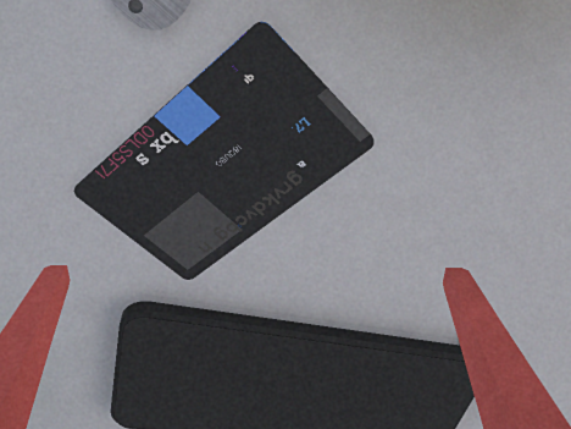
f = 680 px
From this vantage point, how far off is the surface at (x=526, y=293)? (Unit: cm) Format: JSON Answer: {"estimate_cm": 26}
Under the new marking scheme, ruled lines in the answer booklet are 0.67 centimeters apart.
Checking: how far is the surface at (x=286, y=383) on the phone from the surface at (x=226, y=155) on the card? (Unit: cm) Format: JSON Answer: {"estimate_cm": 10}
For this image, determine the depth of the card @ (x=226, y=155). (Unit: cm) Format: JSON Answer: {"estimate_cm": 22}
